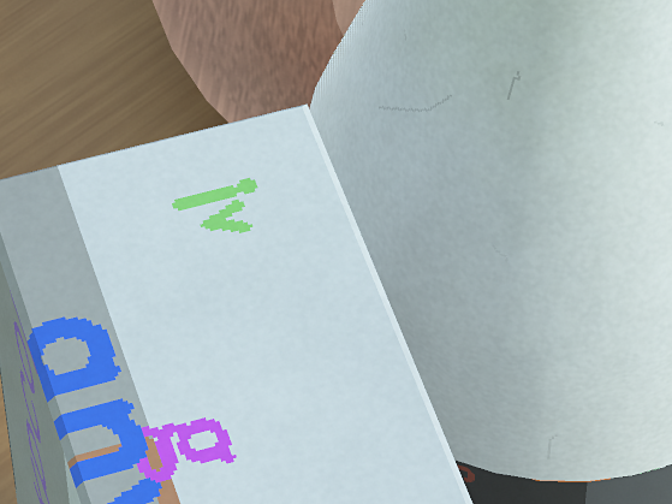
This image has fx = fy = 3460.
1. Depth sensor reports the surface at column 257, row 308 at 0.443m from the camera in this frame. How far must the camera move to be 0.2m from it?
0.243m
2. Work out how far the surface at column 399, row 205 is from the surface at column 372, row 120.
0.013m
